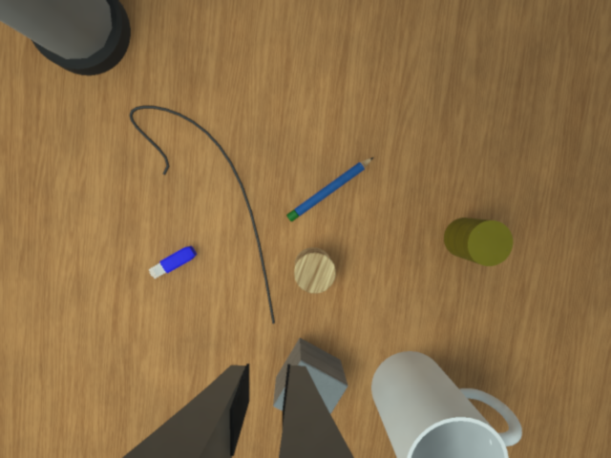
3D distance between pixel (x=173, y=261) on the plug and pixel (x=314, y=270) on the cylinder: 14.8 centimetres
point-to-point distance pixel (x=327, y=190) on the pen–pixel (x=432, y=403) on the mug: 21.8 centimetres
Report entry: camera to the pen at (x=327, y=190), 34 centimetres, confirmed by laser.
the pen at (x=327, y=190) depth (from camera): 34 centimetres
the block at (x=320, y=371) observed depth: 31.2 centimetres
